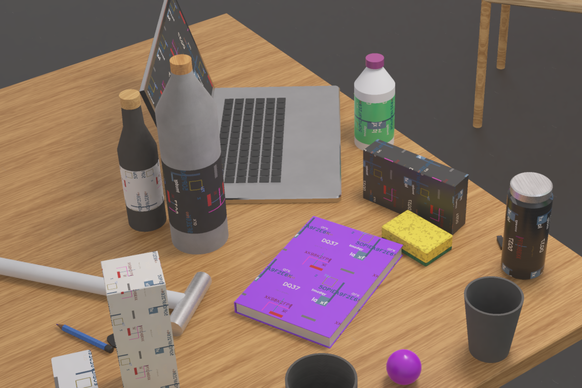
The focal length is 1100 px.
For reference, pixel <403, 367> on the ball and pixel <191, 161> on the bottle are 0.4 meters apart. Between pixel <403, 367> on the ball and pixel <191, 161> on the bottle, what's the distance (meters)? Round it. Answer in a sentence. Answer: The 3D distance between pixel <403, 367> on the ball and pixel <191, 161> on the bottle comes to 0.4 meters.
